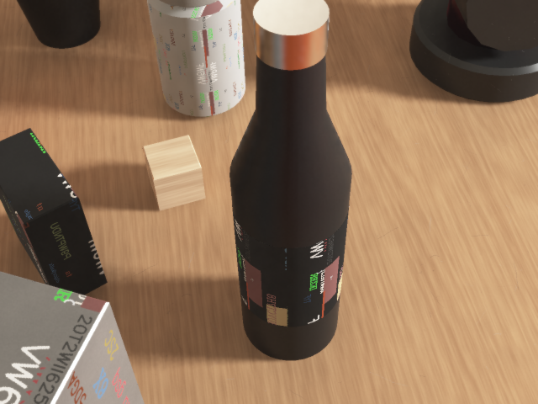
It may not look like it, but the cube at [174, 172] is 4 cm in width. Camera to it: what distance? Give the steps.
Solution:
True size ≈ 4.0 cm, as given
Endpoints: (150, 179), (200, 165)
Size in pixels = √((200 - 150)² + (179 - 165)²) = 52 px
Focal length ≈ 740 px
Depth = focal length · true size / size in pixels = 740 · 4.0 / 52 = 56.9 cm
